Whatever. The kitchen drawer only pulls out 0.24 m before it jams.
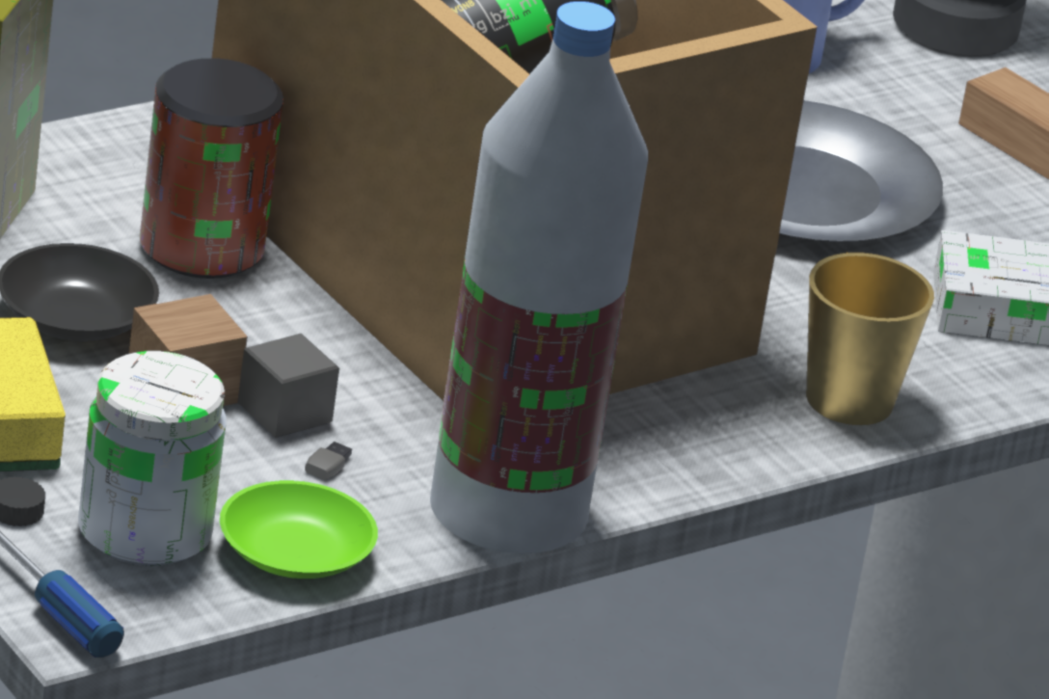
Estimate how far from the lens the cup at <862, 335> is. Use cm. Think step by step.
Physical size ≈ 6.3 cm
Endpoints: (808, 337), (918, 341)
Apparent size = √((918 − 808)² + (341 − 337)²) = 110 px
Focal length ≈ 5180 px
Distance = focal length × physical size / apparent size = 5180 × 6.3 / 110 = 296.7 cm
